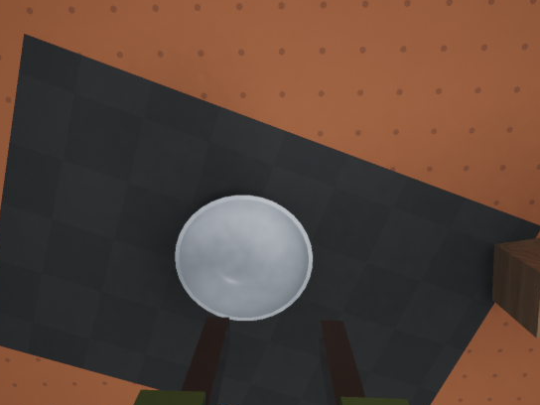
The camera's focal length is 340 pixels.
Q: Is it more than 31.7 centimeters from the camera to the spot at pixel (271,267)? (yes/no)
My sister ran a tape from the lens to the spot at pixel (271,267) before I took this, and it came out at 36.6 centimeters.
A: Yes
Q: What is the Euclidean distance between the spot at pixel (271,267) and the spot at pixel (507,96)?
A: 28.2 centimeters
